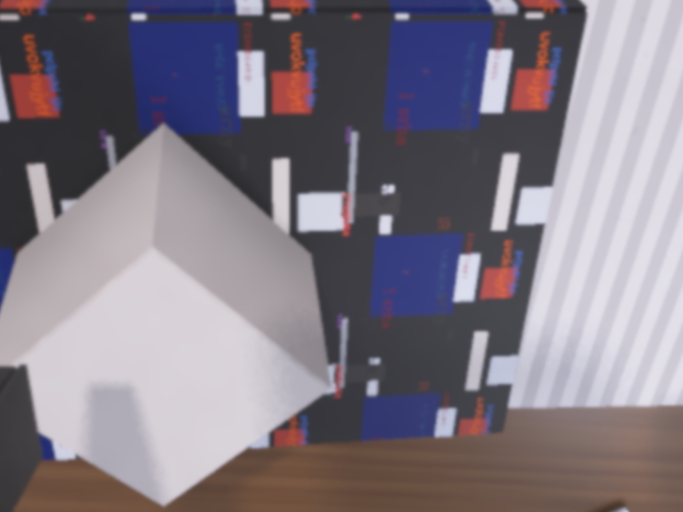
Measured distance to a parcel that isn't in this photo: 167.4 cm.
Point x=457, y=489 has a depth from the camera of 27.8 cm.
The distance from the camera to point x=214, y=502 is 26.9 cm.
